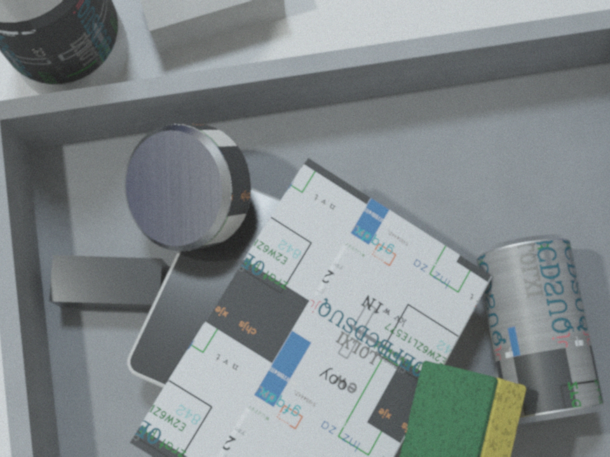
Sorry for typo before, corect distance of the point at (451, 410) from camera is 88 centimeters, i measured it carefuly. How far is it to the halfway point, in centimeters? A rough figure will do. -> 44 centimeters
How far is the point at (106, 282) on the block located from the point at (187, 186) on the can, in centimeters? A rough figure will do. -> around 13 centimeters
